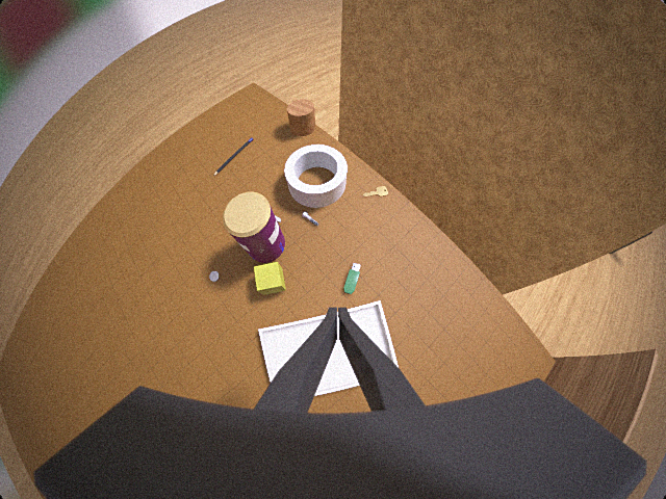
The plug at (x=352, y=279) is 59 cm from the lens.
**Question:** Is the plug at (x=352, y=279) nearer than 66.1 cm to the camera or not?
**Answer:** Yes

